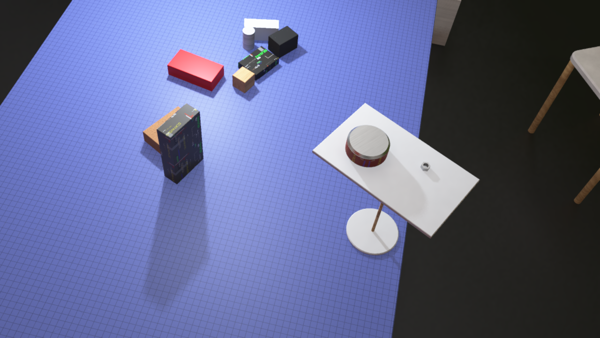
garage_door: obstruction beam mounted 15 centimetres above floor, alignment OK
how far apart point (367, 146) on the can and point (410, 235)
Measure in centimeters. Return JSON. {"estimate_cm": 125.7}
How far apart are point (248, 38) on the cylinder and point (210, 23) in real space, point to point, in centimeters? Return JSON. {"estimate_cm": 16.1}
